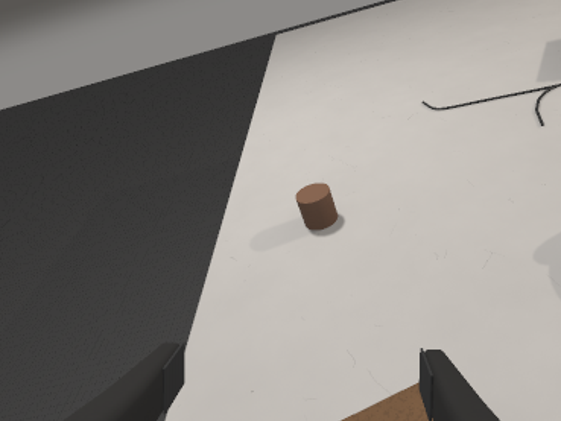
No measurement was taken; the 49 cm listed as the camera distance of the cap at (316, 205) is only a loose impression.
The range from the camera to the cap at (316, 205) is 40.4 cm.
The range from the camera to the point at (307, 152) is 55.8 cm.
